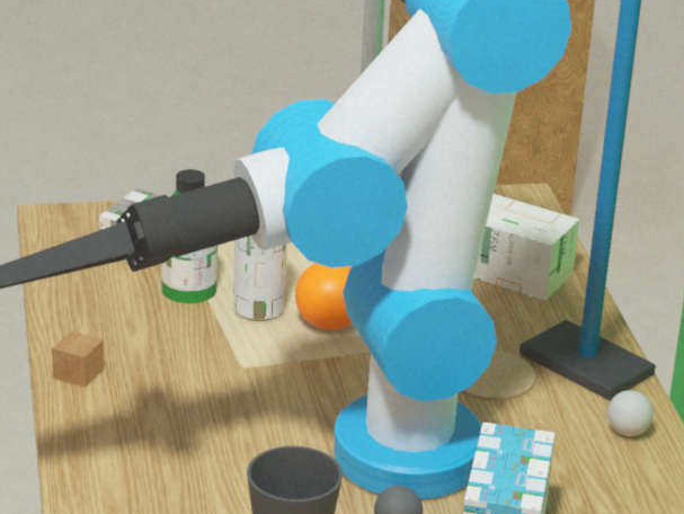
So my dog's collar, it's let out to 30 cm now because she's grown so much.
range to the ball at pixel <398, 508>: 177 cm
